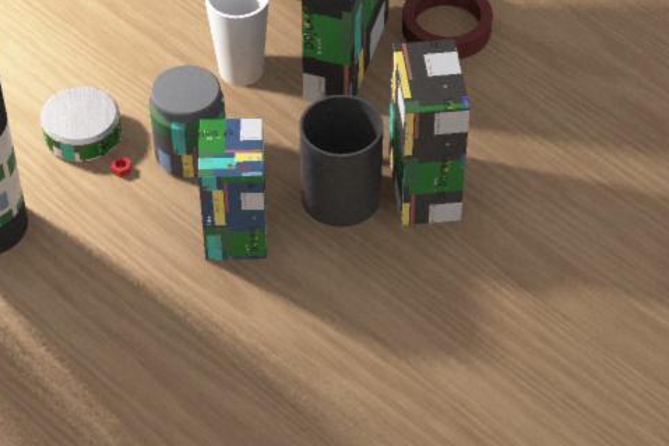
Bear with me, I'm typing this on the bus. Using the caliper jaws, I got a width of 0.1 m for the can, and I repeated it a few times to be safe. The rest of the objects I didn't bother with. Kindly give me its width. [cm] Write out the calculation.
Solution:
True span ~ 10.0 cm (given)
Answer: 10.0 cm
